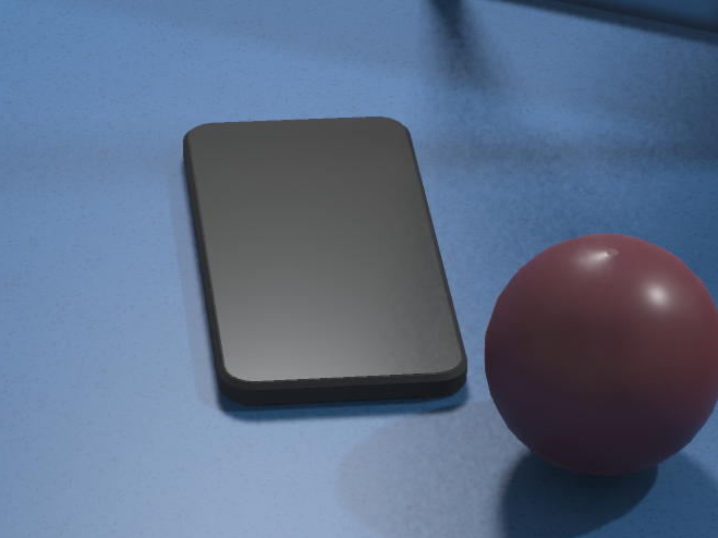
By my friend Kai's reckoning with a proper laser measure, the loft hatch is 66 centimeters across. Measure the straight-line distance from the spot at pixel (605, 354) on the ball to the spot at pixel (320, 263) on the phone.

14.2 centimeters

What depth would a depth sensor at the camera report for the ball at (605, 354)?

98.9 centimeters

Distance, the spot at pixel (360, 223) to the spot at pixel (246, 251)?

3.8 centimeters

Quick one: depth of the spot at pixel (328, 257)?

110.8 centimeters

